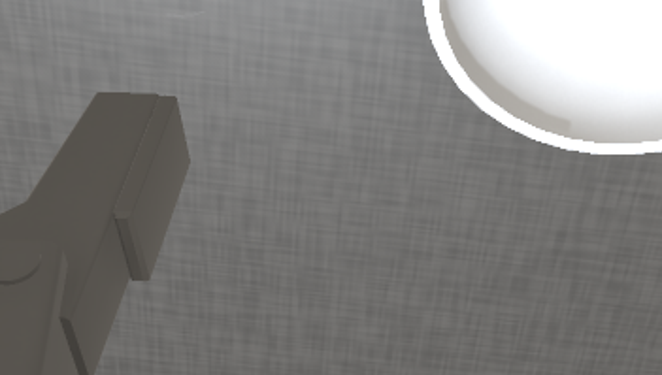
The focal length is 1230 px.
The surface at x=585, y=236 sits 12.1 inches from the camera.
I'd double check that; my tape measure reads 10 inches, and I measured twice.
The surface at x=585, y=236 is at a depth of 10 inches.
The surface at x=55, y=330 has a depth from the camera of 3.5 inches.
